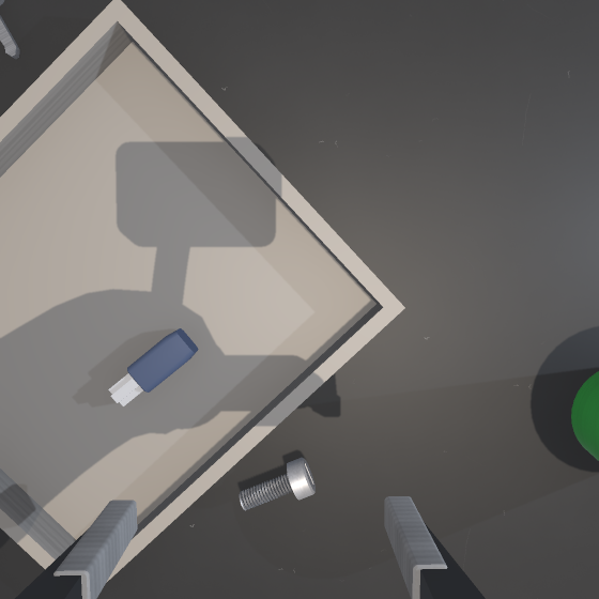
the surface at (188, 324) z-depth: 8.2 inches
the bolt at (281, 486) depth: 8.2 inches
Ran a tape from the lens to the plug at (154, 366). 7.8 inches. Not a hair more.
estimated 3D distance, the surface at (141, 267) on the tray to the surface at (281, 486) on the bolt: 5.3 inches
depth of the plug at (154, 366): 7.8 inches
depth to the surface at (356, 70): 7.9 inches
